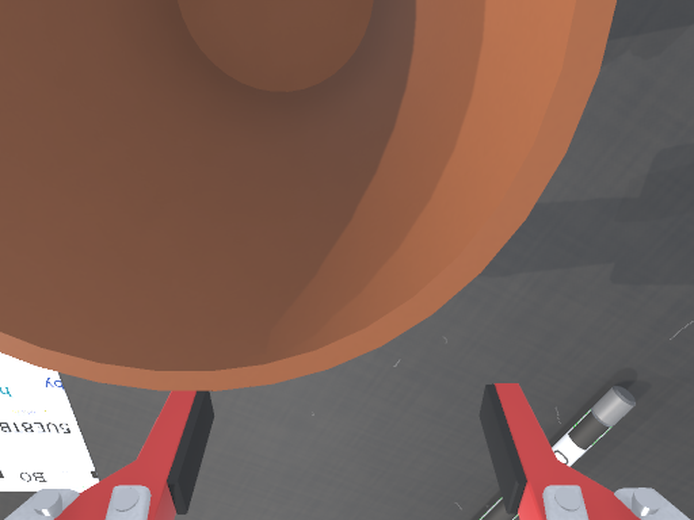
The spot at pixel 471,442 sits 8 inches from the camera.
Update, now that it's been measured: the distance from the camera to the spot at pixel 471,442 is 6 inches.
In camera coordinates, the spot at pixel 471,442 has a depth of 6 inches.
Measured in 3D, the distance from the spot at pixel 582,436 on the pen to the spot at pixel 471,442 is 1.2 inches.
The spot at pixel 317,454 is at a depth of 6.1 inches.
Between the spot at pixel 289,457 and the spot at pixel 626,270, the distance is 4.4 inches.
